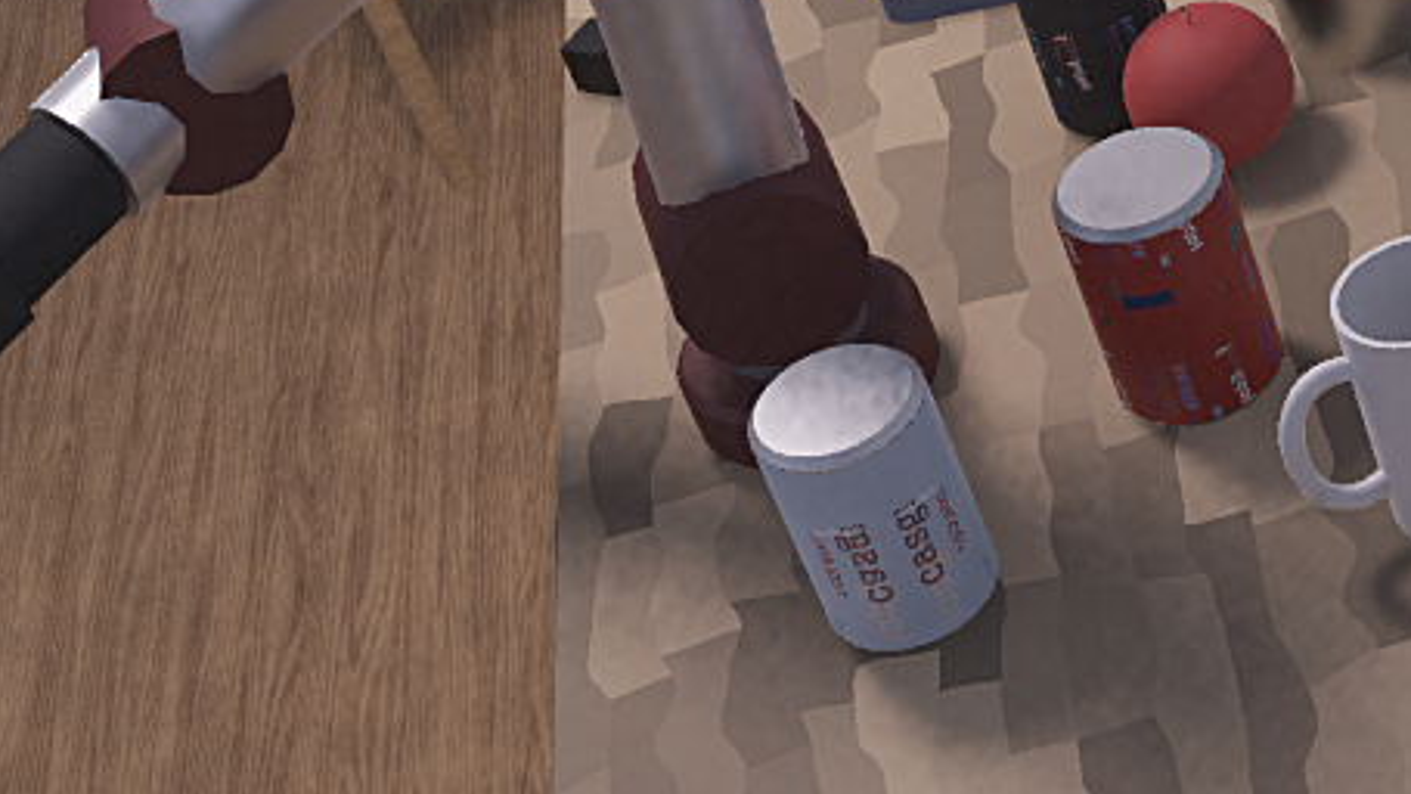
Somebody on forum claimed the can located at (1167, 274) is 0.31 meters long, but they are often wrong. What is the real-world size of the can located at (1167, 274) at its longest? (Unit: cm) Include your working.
Depth ≈ 156.8 cm
Edges: (1119, 134), (1214, 419)
Apparent size = √((1214 − 1119)² + (419 − 134)²) = 300 px
Focal length ≈ 3760 px
Real size = depth × apparent size ÷ focal length = 156.8 × 300 ÷ 3760 = 12.5 cm
